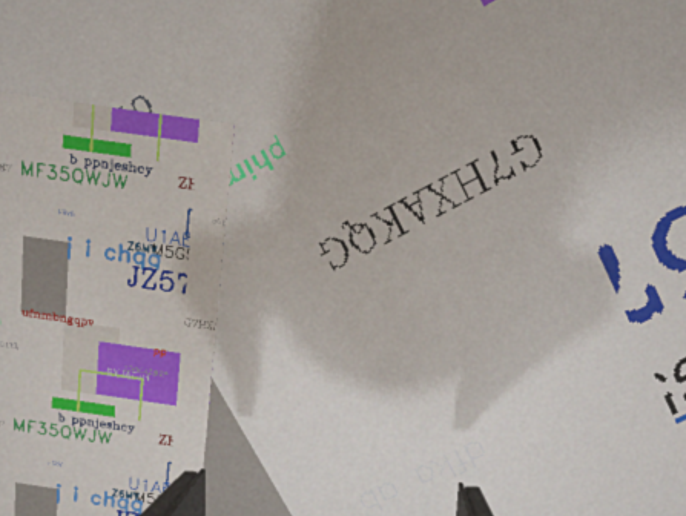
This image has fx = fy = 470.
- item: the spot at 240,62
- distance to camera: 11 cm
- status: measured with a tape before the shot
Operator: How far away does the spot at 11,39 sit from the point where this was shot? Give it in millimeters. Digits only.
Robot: 115
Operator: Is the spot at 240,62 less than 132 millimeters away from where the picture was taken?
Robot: Yep
